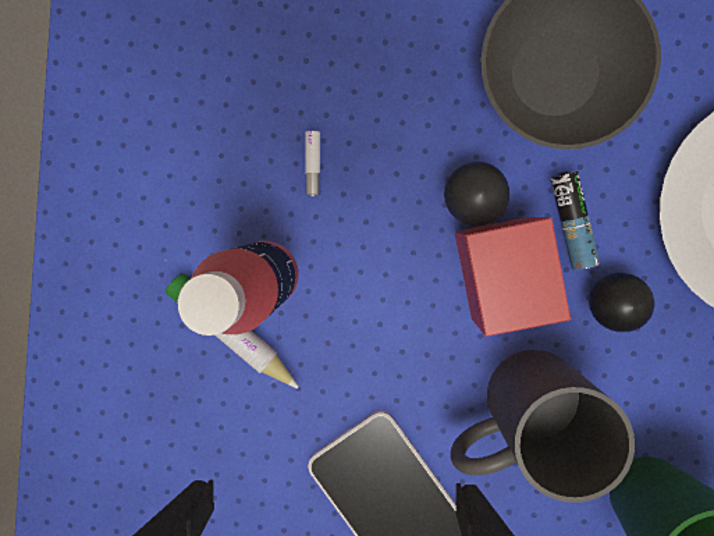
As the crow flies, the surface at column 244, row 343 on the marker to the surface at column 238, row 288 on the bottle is 12 cm.
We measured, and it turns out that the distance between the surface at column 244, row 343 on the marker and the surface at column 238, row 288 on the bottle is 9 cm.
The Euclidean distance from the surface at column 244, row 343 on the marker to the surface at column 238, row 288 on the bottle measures 9 cm.
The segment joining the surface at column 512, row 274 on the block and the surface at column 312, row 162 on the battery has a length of 11 cm.
